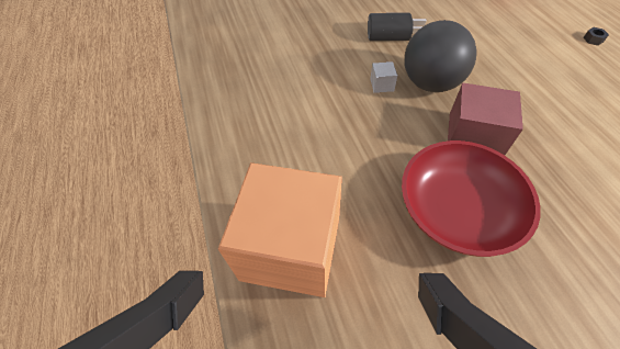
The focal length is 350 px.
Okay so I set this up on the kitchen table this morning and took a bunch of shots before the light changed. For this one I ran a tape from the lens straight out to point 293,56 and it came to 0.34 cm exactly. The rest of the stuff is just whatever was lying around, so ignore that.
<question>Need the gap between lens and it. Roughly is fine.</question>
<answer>0.34 cm can't be right. It looks like about 0.34 metres.</answer>
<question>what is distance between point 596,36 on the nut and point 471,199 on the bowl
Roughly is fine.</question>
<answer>0.24 metres</answer>
